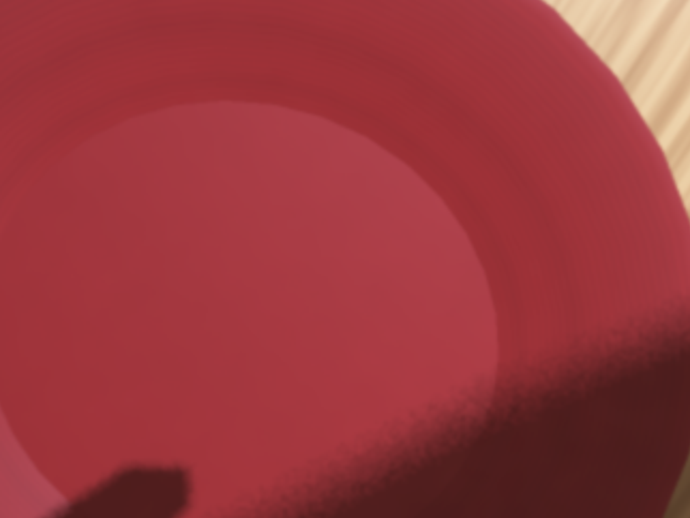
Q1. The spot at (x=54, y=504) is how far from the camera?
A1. 28.4 cm

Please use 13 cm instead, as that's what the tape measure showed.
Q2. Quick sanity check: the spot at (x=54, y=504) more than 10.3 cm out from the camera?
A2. Yes

